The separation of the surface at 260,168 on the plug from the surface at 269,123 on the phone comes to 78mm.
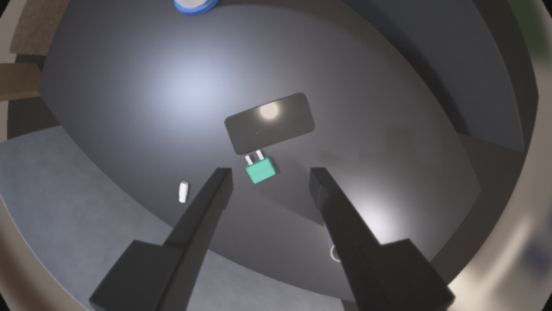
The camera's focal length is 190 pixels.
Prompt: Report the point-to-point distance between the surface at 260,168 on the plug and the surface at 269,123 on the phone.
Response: 78mm

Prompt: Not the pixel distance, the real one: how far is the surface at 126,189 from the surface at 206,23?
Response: ~408mm

